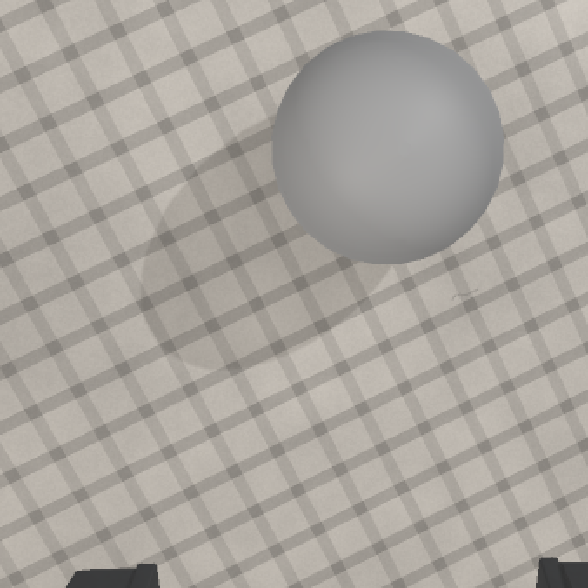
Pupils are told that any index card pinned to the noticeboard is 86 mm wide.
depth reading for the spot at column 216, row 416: 209 mm
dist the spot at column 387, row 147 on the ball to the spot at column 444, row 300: 76 mm
